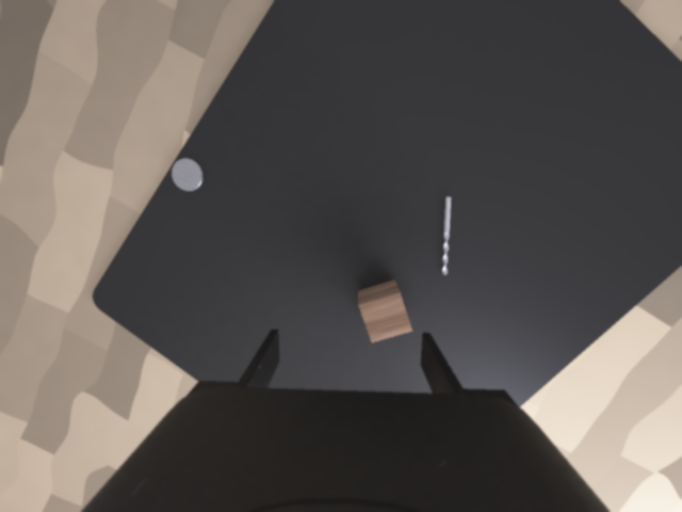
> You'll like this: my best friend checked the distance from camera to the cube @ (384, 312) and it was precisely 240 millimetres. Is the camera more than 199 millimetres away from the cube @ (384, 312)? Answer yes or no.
yes
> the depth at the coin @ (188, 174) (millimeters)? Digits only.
261
